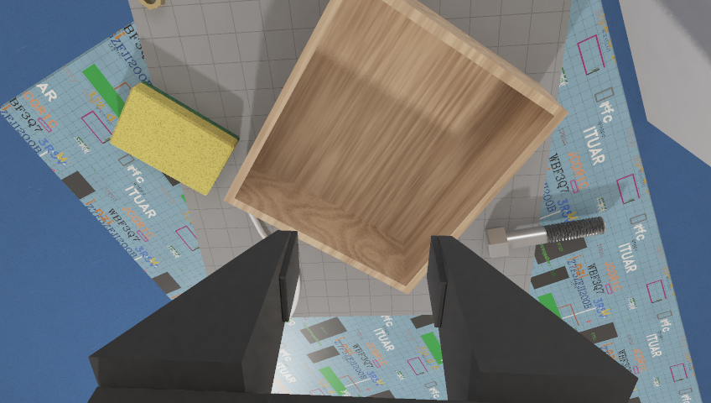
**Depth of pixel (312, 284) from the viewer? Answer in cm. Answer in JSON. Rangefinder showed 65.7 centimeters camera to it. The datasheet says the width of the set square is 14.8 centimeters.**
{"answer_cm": 65.7}

